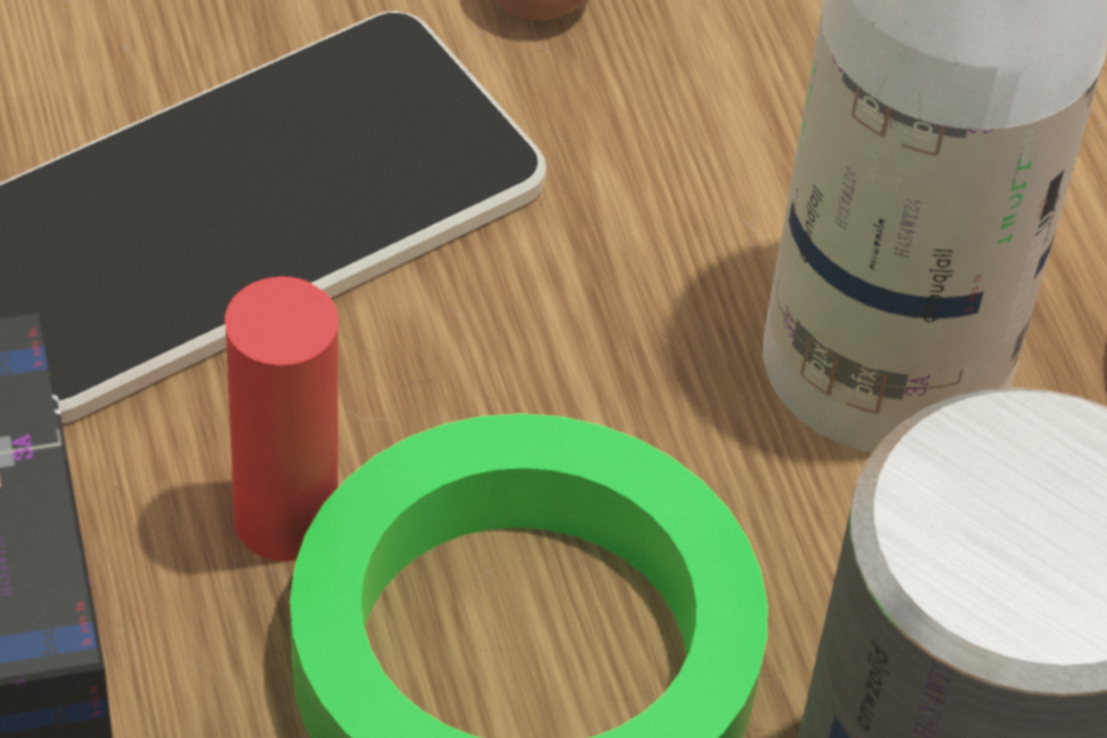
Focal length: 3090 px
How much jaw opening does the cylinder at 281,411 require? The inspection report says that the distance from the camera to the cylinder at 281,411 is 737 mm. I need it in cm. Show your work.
Depth ≈ 73.7 cm, as given
Edges: (229, 419), (336, 419)
Apparent size = 336 - 229 = 107 px
Real size = depth * apparent size / focal length = 73.7 * 107 / 3090 = 2.6 cm
